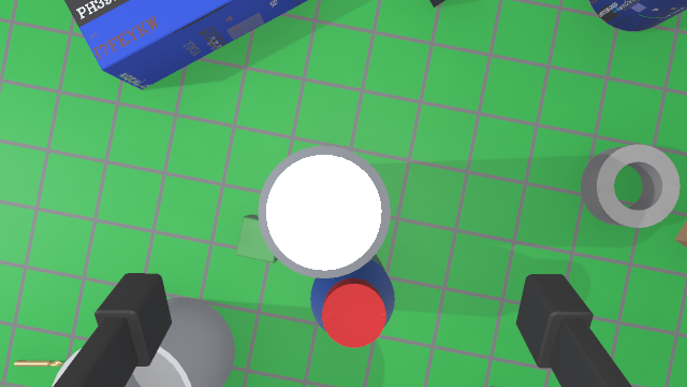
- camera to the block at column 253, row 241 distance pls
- approximately 10.8 inches
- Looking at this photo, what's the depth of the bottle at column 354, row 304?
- approximately 7.9 inches
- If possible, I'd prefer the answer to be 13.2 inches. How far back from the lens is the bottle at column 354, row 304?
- approximately 7.9 inches
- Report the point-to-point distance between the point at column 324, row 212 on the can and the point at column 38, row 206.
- approximately 9.7 inches
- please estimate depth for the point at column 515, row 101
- approximately 11.8 inches
